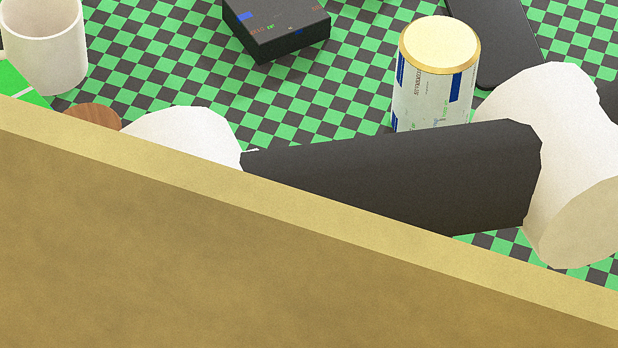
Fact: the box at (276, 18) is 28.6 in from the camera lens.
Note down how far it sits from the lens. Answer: 28.6 in
